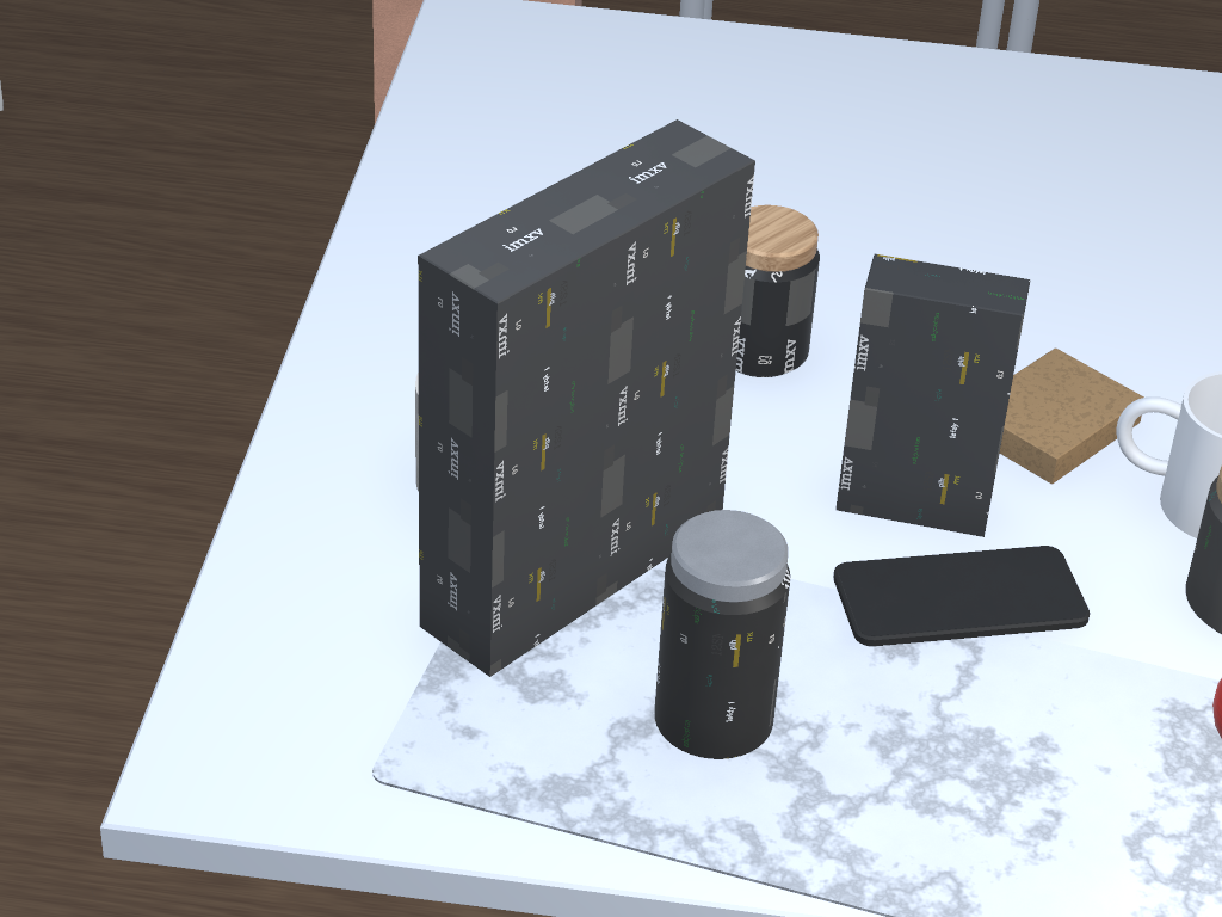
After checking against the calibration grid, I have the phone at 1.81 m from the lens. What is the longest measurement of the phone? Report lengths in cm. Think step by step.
Depth ~ 181.0 cm (your figure)
Edges: (842, 605), (1077, 586)
Size in the image = sqrt((1077 - 842)**2 + (605 - 586)**2) = 236 px
Focal length ~ 2550 px
True size = depth * size in the image / focal length = 181.0 * 236 / 2550 = 16.8 cm
